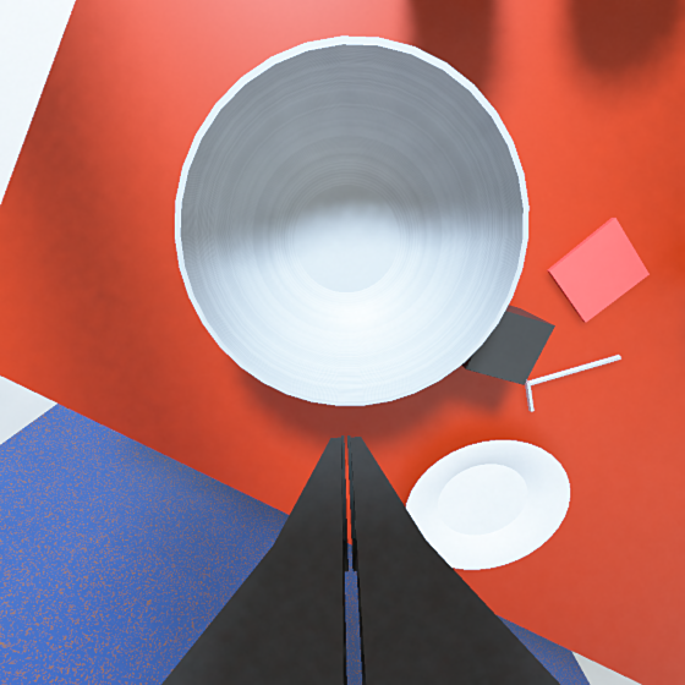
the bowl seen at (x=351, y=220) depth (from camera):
10.3 in
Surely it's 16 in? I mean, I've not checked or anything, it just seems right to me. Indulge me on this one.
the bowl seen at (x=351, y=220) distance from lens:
10.3 in
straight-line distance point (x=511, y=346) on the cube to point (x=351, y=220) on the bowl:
5.8 in
